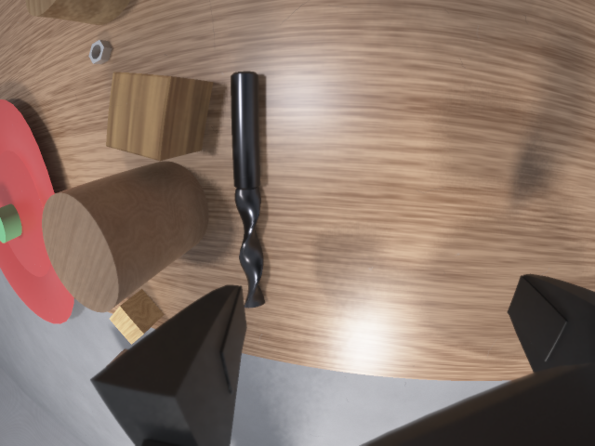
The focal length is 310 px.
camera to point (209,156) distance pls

About 5.6 inches

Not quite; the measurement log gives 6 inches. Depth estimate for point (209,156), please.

6 inches

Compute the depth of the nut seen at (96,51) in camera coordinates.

About 5.7 inches

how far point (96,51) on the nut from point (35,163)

About 4.1 inches

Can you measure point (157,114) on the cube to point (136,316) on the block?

About 5.5 inches

